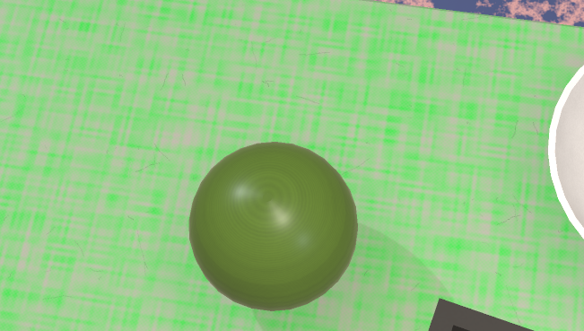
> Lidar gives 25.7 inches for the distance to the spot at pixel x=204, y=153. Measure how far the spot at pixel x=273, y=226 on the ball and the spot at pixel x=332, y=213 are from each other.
Roughly 1.3 inches
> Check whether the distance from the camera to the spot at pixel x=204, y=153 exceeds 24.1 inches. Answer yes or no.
Yes
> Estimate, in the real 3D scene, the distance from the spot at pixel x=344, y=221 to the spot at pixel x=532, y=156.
Roughly 5.5 inches
